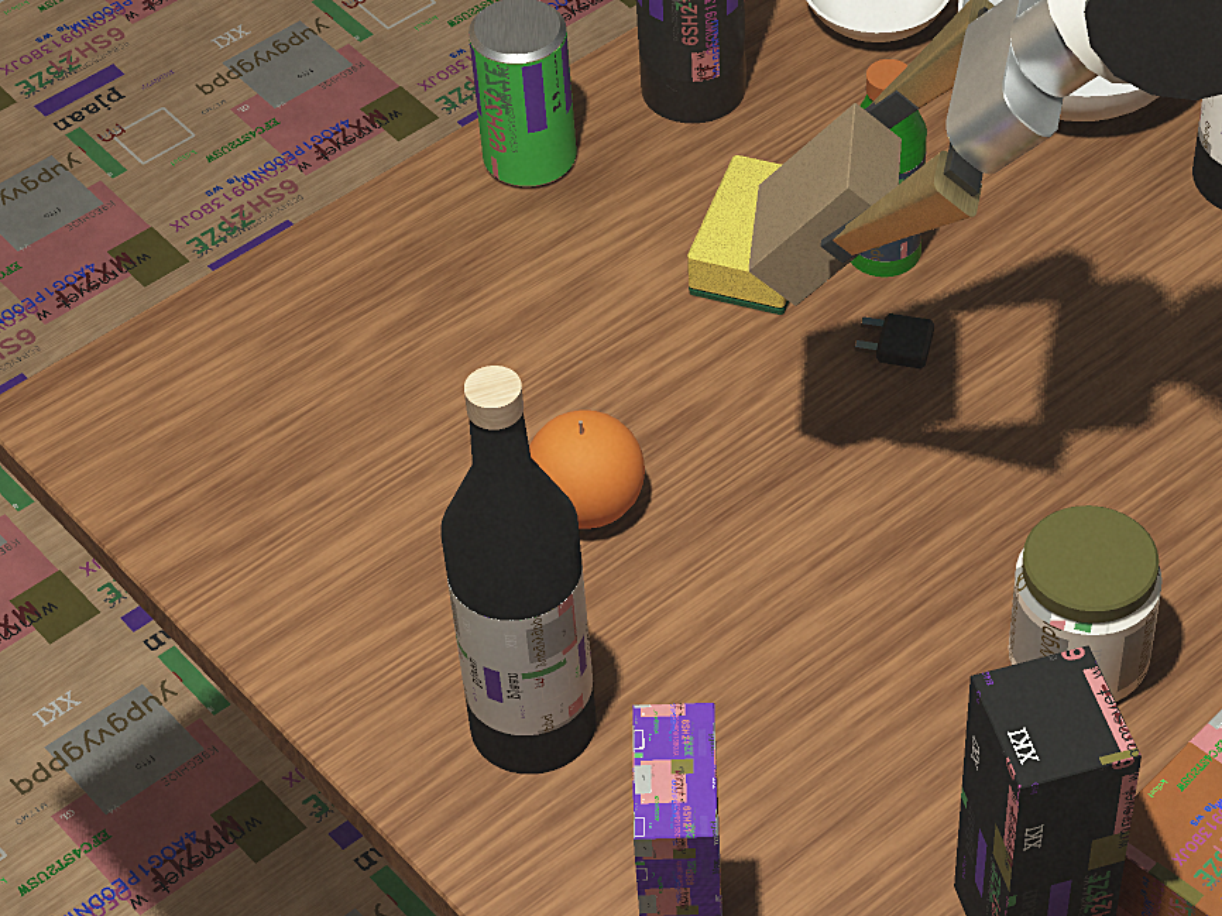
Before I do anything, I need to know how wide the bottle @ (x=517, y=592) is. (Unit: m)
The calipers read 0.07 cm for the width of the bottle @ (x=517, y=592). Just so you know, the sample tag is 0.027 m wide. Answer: That 0.07 cm doesn't fit this picture. I'd estimate 0.07 m.
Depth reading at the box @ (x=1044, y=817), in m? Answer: It's 1.51 m away.
